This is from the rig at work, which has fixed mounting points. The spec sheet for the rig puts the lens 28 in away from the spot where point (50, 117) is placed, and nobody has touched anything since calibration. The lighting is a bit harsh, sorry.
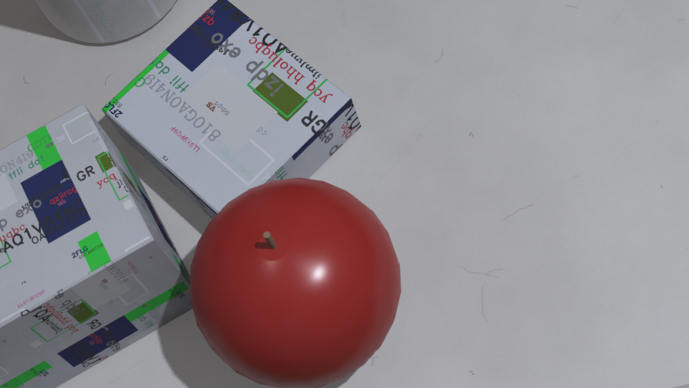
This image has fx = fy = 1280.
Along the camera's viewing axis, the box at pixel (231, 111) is 25.7 in out.
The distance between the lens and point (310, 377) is 22.3 in.
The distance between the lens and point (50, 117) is 28 in.
